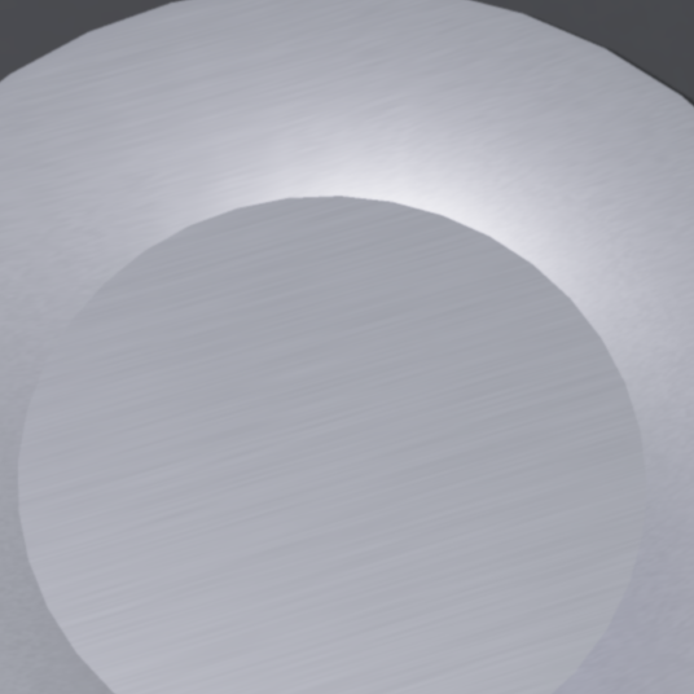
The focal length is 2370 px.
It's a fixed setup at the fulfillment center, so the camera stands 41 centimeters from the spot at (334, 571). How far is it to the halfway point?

It works out to 20.5 centimeters.

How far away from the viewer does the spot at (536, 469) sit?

It's 41.9 centimeters away.

